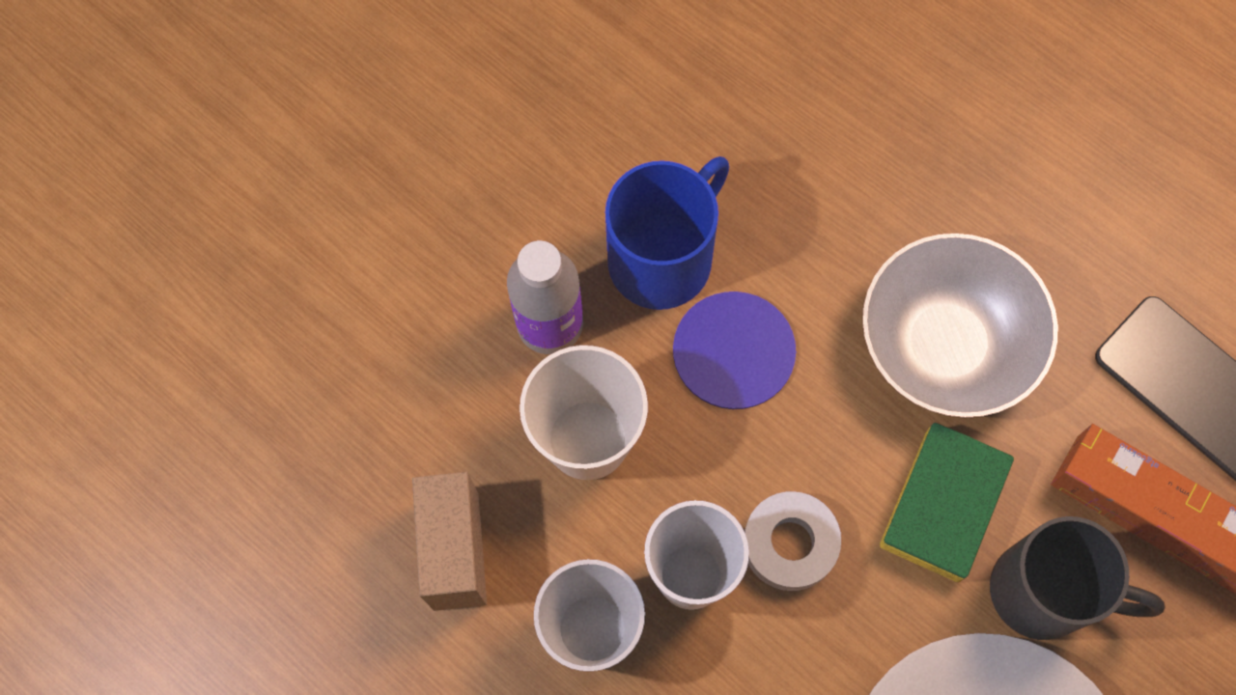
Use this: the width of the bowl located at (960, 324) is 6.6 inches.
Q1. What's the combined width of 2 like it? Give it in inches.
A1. 13.2 inches

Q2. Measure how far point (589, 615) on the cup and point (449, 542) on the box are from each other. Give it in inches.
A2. About 5.8 inches

